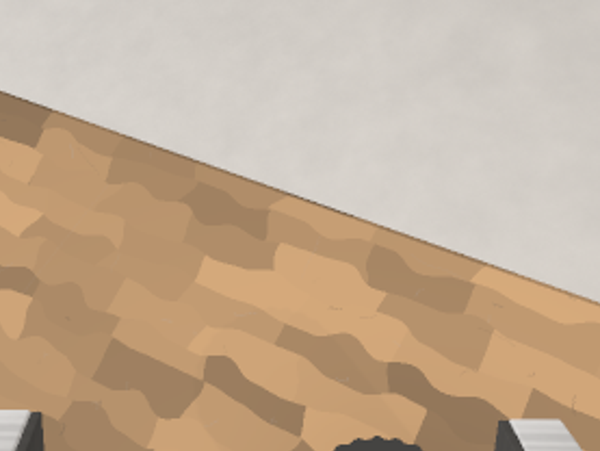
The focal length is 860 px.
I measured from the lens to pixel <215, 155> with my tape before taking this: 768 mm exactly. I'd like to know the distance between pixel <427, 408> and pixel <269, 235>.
53 mm
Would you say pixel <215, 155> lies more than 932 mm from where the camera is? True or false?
false
